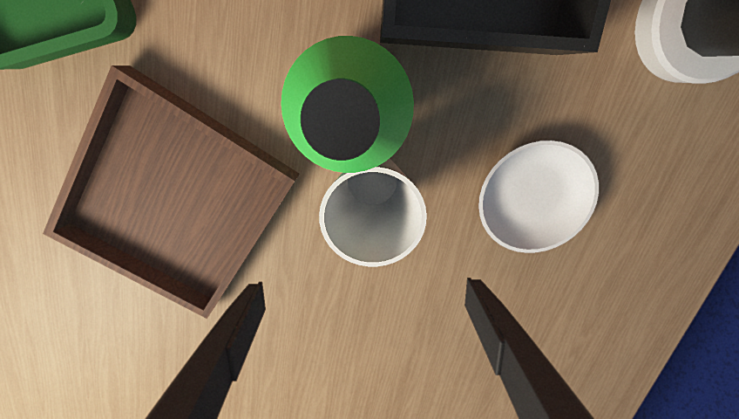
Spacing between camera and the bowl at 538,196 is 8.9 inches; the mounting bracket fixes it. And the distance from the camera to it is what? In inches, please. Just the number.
8.9

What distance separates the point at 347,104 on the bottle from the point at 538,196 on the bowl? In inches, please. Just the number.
6.6

